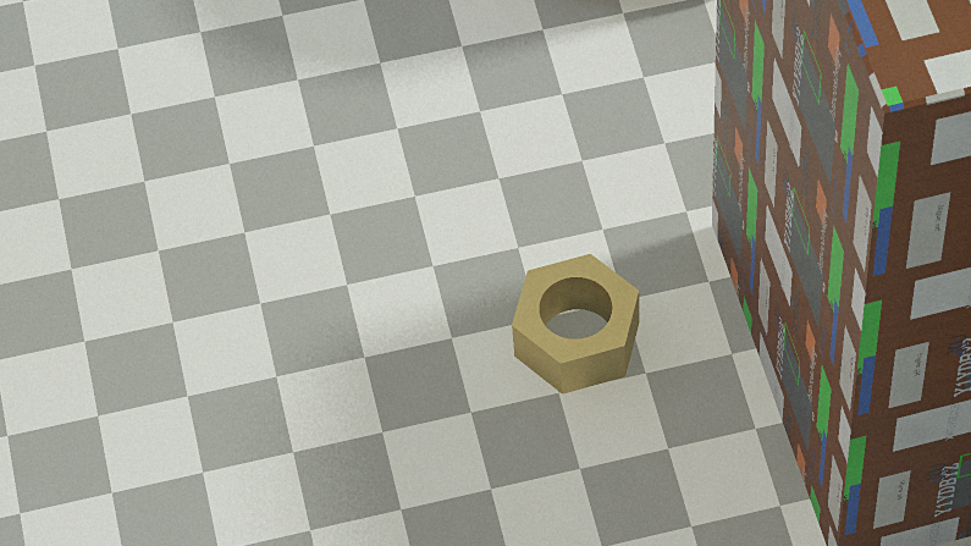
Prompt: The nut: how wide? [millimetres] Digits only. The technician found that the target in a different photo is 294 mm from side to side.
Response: 27

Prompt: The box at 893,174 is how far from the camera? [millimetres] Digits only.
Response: 505

